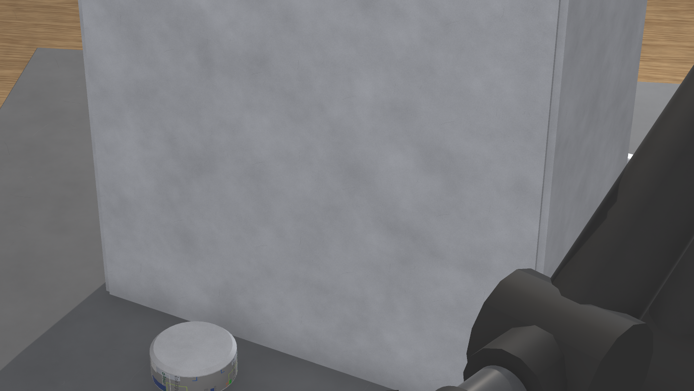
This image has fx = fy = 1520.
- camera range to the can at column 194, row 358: 146 centimeters
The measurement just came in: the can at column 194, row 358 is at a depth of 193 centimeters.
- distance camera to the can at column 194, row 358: 193 centimeters
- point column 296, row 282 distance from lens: 194 centimeters
